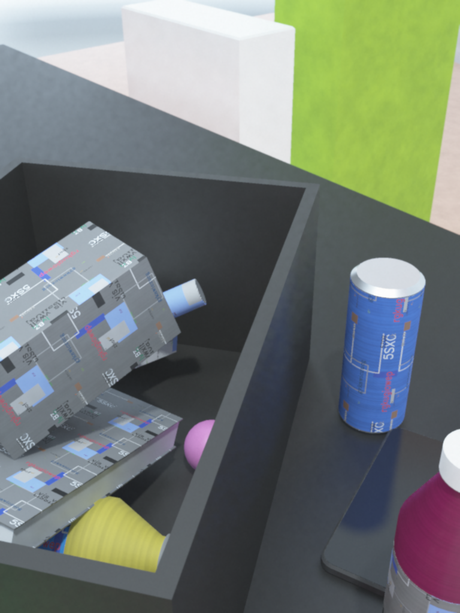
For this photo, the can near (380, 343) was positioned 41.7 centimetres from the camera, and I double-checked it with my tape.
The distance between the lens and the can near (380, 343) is 41.7 centimetres.
